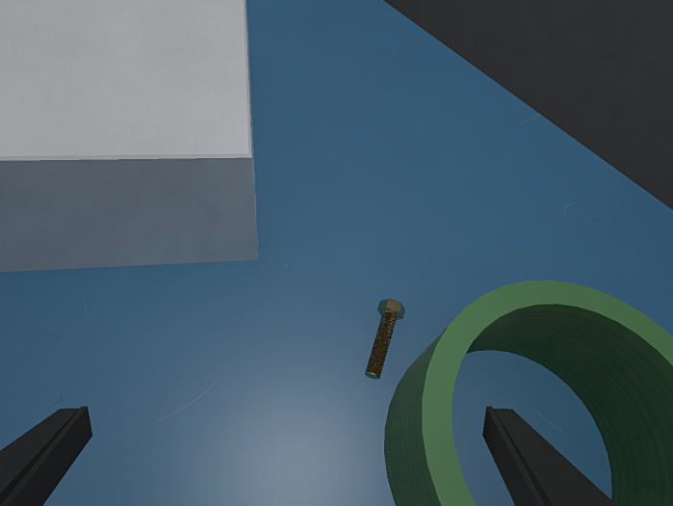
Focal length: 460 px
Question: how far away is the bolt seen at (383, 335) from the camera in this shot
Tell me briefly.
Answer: The z-distance from the camera to the bolt seen at (383, 335) is 17.5 cm.

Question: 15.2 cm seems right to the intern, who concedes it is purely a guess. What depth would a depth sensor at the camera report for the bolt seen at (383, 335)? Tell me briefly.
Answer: In camera coordinates, the bolt seen at (383, 335) has a depth of 17.5 cm.

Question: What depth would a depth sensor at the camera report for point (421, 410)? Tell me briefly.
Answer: Point (421, 410) is at a depth of 12.4 cm.

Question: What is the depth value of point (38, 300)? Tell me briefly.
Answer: Measured from the camera, point (38, 300) is 17.3 cm away.

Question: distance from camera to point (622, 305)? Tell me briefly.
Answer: The depth of point (622, 305) is 14.6 cm.

